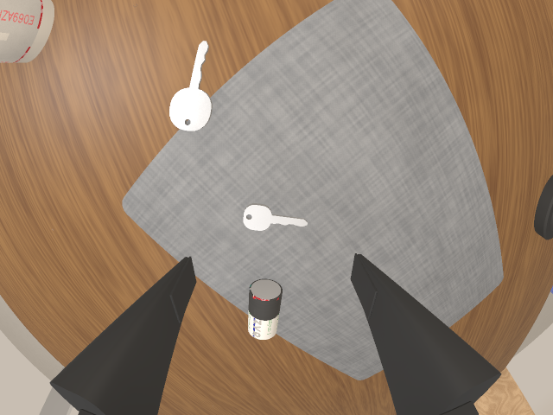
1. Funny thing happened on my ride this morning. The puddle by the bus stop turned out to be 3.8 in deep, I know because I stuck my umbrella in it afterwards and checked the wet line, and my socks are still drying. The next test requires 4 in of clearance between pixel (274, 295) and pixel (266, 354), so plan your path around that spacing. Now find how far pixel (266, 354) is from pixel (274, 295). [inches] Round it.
5 in
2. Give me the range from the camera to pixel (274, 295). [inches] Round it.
7 in
